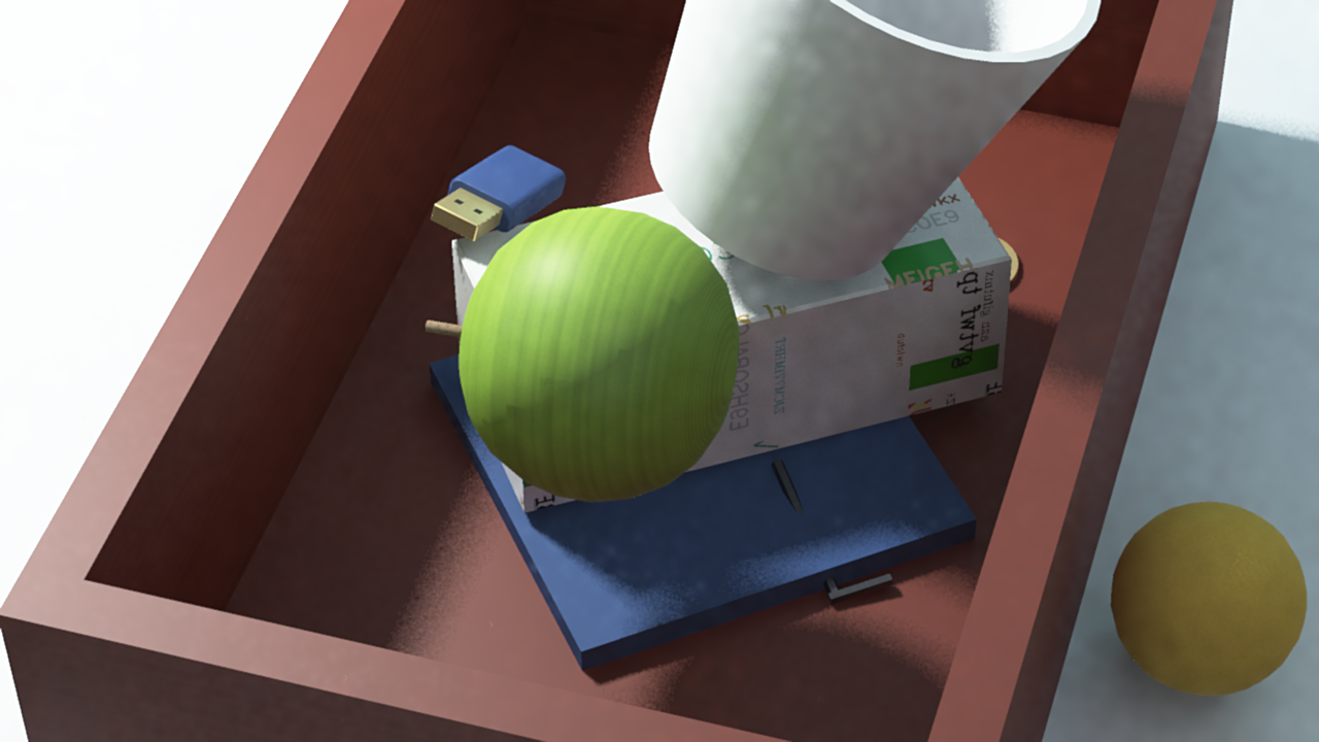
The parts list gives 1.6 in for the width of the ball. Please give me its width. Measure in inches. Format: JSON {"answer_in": 1.6}
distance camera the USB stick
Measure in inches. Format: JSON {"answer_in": 29.8}
